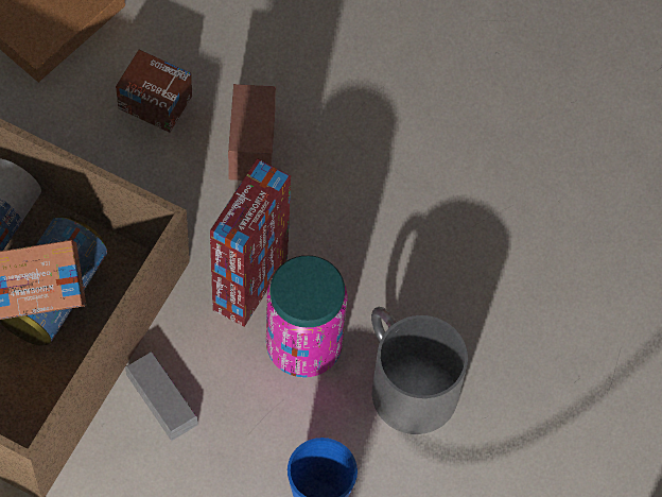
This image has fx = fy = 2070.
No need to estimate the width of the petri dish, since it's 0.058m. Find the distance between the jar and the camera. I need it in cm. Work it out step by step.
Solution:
Physical size ≈ 7.6 cm
Edge pixels: (266, 315), (345, 315)
Size in the image = 345 - 266 = 79 px
Depth = focal length × physical size / size in the image = 2070 × 7.6 / 79 = 199.1 cm
